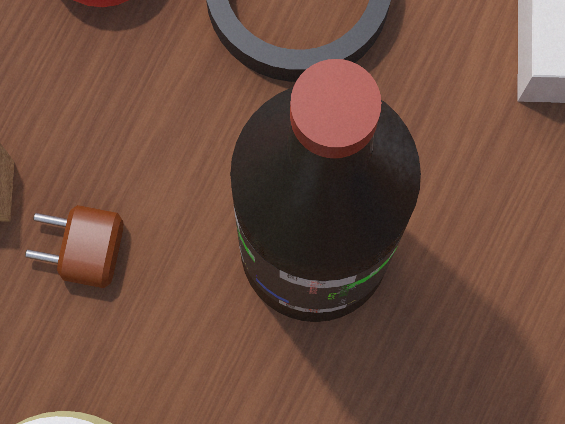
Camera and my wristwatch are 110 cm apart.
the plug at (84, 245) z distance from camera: 81 cm
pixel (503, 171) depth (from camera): 84 cm
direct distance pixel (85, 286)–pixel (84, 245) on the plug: 3 cm
